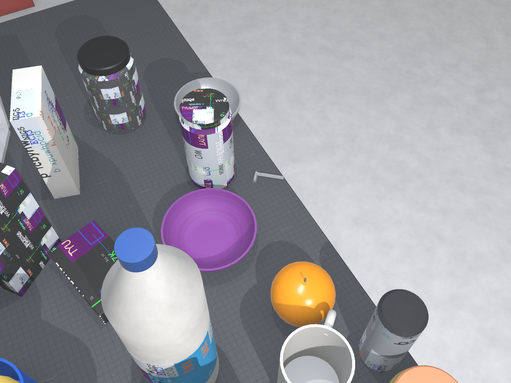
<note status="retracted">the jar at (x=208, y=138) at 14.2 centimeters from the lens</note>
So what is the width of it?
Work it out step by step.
Depth: about 71.4 cm
Edges: (183, 140), (232, 137)
Size in pixels = sqrt((232 - 183)^2 + (140 - 137)^2) = 49 px
Focal length: about 520 px
Physical size = depth * size in pixels / focal length = 71.4 * 49 / 520 = 6.7 cm
